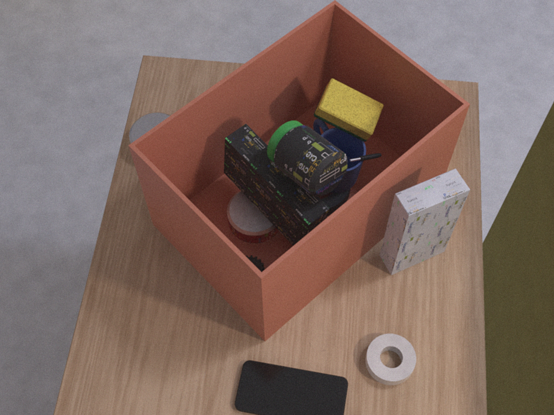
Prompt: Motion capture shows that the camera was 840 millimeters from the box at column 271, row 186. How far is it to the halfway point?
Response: 420 millimeters

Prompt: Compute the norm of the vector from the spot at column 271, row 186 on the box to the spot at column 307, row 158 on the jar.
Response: 70 millimeters

